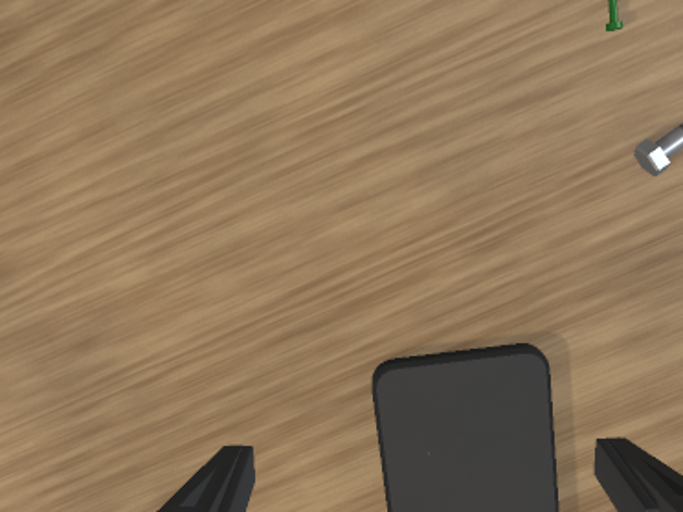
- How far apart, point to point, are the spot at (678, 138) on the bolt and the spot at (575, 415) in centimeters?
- 11.8 centimetres
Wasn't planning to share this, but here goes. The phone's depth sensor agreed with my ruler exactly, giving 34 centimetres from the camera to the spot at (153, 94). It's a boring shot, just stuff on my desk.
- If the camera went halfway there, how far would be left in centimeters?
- 17 centimetres
